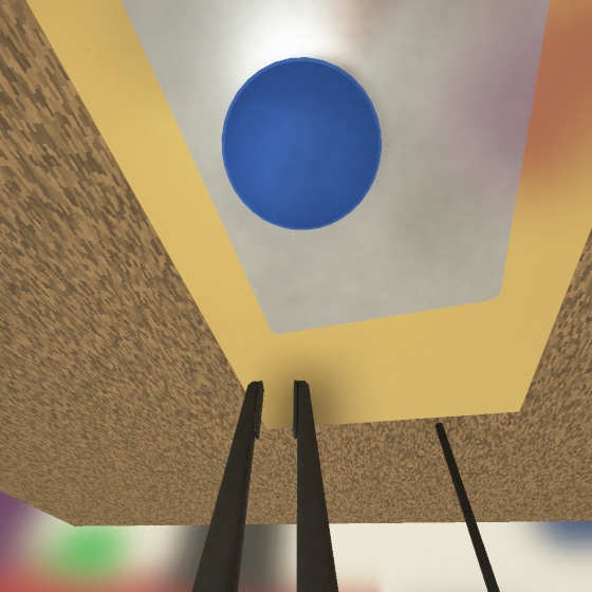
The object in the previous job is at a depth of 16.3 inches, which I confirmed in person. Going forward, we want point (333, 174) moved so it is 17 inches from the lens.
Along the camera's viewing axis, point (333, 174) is 14.8 inches out.
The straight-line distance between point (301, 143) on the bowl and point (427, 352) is 17.2 inches.
